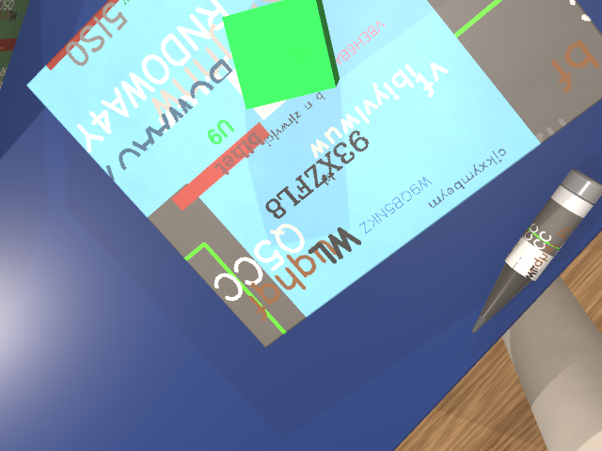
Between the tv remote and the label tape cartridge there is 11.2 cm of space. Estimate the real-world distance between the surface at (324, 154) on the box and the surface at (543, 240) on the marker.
11.5 cm
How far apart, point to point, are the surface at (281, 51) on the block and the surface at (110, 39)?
9 cm
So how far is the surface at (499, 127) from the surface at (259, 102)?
10.6 cm
